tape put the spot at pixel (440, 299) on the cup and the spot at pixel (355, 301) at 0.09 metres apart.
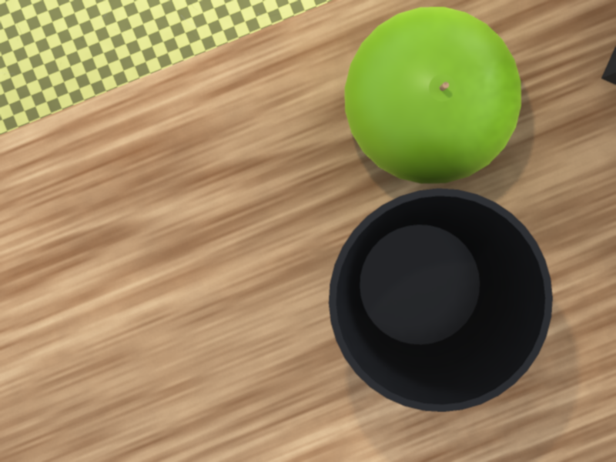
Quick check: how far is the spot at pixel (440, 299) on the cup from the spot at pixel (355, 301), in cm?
9 centimetres
